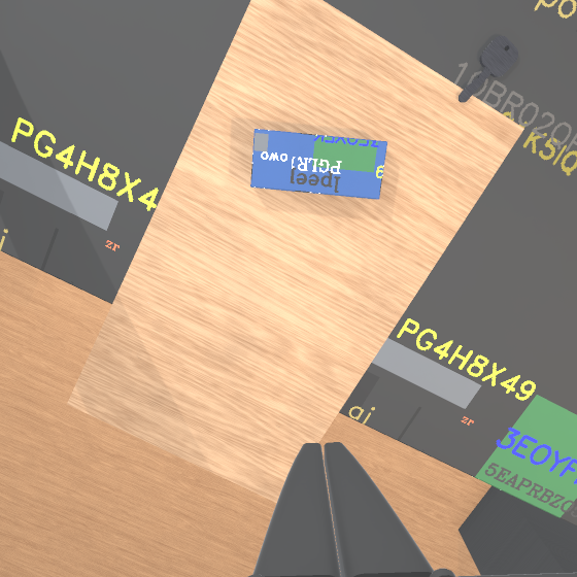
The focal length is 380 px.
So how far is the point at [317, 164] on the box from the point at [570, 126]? 0.221 m.
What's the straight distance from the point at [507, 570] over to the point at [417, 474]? 0.384 m.
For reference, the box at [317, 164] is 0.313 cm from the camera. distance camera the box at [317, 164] It looks closer to 0.313 m, so I'd double-check that 0.313 cm.
